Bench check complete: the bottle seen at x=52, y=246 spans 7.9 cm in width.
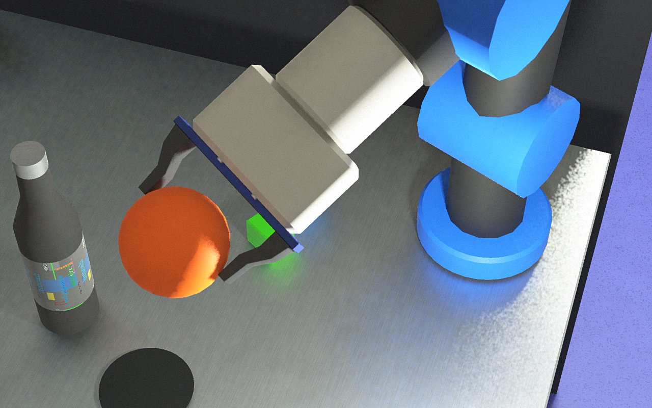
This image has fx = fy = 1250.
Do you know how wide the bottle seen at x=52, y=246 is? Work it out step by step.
True size = 7.9 cm (from the question)
There's nothing to calculate: the width is 7.9 cm.
